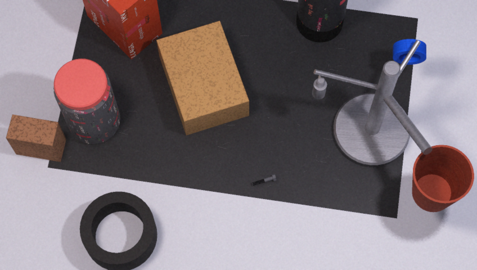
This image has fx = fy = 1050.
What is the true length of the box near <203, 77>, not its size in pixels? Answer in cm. 15 centimetres.
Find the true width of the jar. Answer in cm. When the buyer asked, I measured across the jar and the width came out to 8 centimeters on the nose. 8 centimetres.
